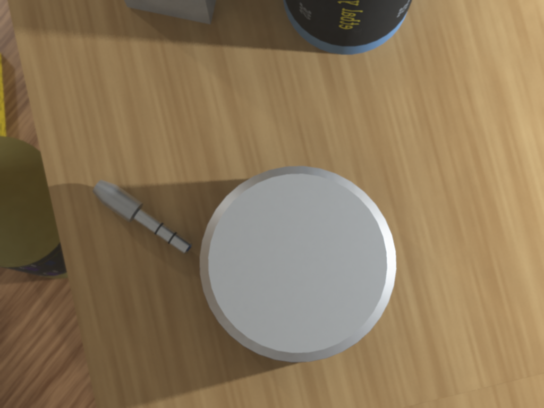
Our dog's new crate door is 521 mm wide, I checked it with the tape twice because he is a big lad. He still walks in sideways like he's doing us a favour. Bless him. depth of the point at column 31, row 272 About 732 mm
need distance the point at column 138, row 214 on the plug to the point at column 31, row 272 About 262 mm
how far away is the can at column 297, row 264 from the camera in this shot About 465 mm
